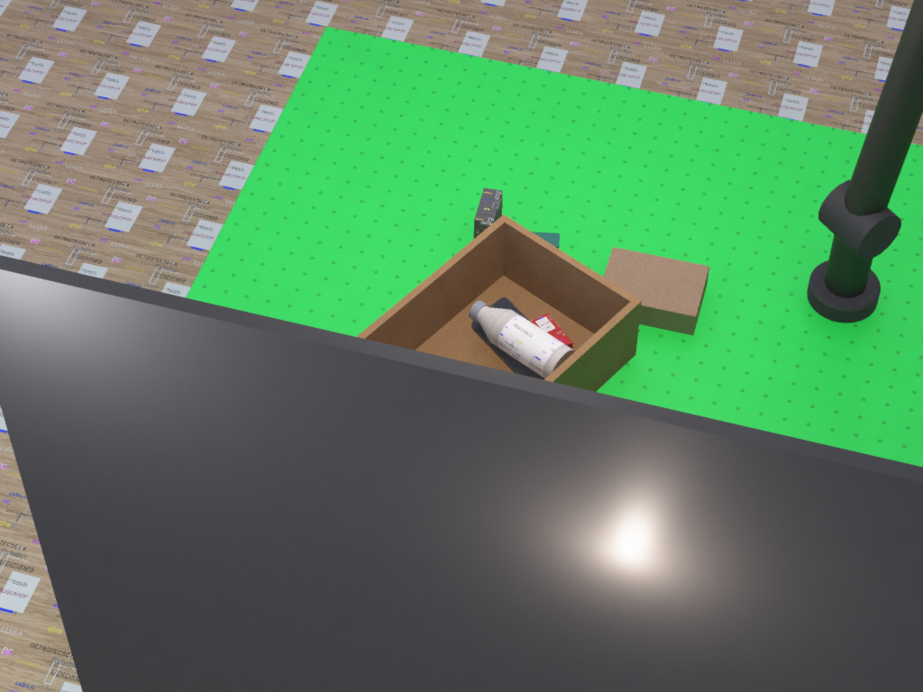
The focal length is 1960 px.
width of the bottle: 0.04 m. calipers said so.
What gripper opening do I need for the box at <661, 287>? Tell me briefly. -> 0.1 m wide.
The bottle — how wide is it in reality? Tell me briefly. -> You said it's 0.04 m.
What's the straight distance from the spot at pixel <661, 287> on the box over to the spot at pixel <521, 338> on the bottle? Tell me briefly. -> It comes to 0.19 m.
